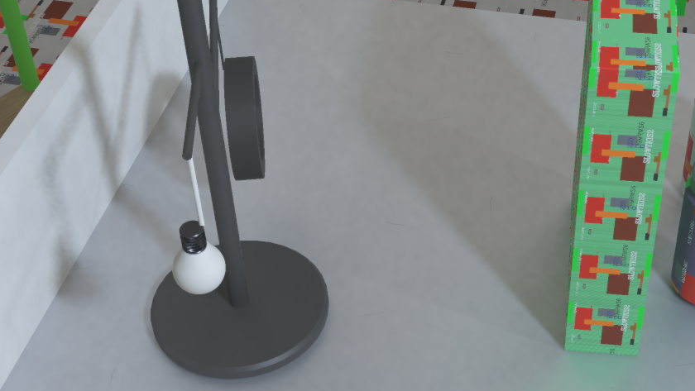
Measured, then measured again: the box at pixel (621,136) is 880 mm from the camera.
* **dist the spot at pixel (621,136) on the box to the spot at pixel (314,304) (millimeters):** 322
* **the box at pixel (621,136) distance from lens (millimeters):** 880
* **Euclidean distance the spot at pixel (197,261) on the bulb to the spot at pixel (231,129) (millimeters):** 213
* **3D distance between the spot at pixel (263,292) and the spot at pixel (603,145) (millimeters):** 342
